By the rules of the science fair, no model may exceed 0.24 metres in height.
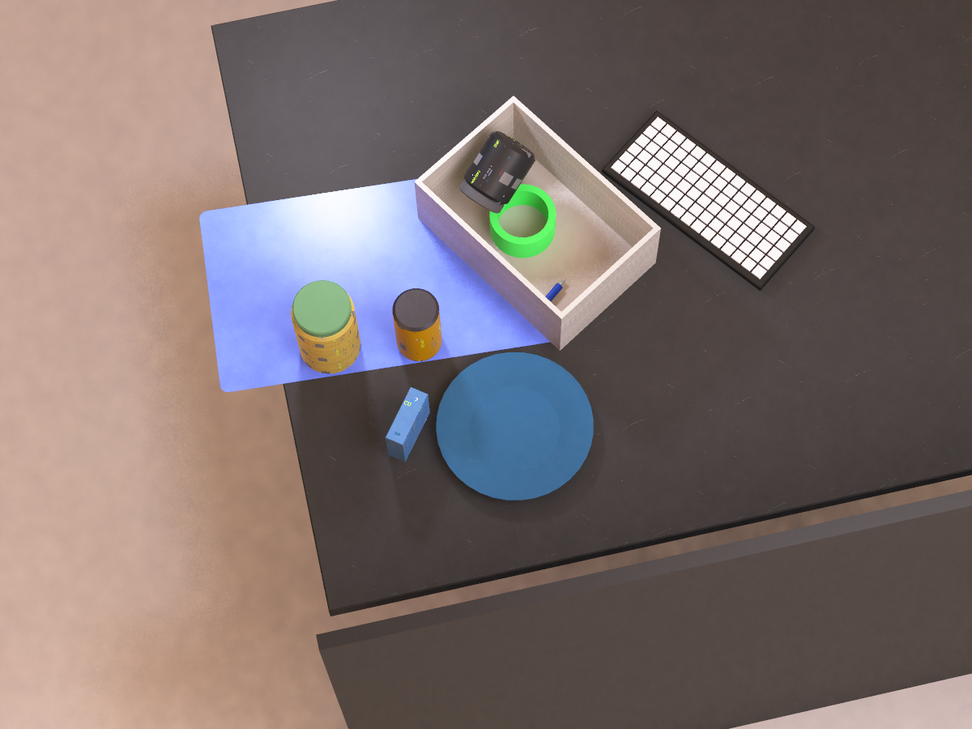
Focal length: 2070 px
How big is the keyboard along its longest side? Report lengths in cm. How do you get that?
Distance from the camera ~ 308.6 cm
Edges: (629, 140), (788, 259)
Size in the image = sqrt((788 - 629)**2 + (259 - 140)**2) = 199 px
Actual size = distance from the camera * size in the image / focal length = 308.6 * 199 / 2070 = 29.7 cm
